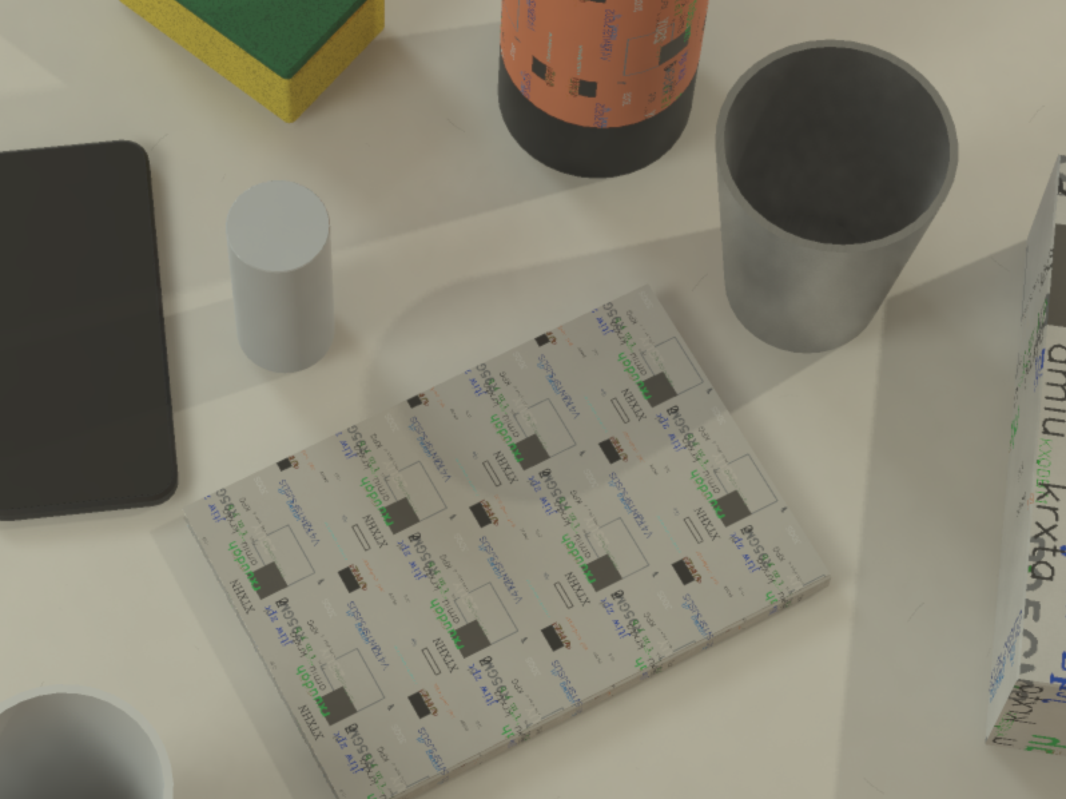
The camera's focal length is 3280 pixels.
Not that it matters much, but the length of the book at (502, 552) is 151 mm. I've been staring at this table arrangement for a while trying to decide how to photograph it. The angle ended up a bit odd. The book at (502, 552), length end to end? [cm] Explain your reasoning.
Physical size ≈ 15.1 cm, as given
No estimate is needed, so the answer is 15.1 cm.
